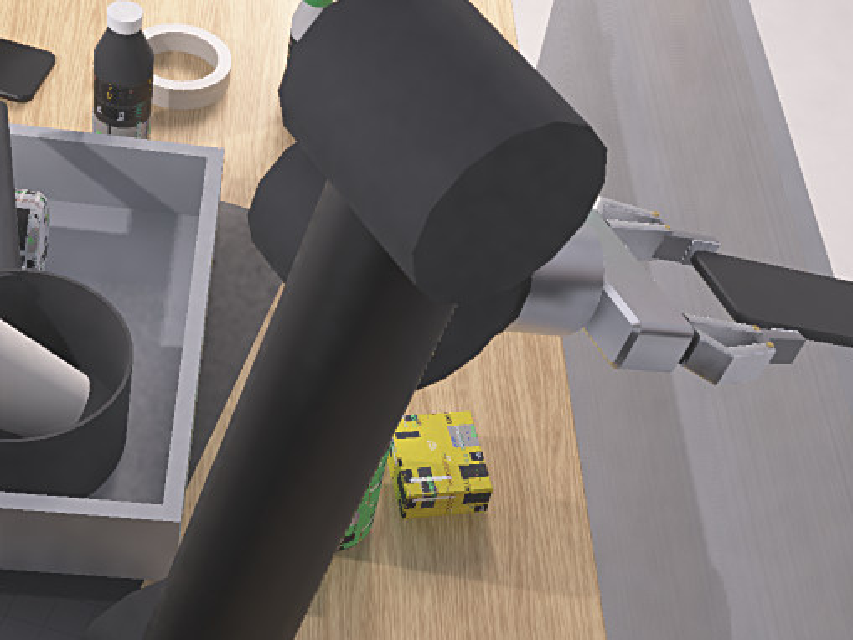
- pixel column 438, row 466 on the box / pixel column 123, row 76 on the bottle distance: 453 mm
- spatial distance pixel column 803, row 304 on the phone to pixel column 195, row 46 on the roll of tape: 808 mm
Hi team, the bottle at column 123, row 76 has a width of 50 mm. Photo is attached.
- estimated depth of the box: 1313 mm
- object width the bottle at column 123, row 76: 50 mm
